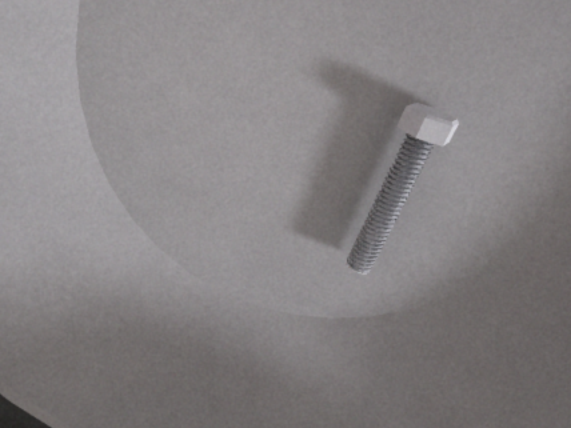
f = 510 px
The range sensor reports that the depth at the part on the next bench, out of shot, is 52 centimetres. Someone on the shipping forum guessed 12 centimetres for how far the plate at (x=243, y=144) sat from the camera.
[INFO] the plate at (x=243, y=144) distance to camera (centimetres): 9
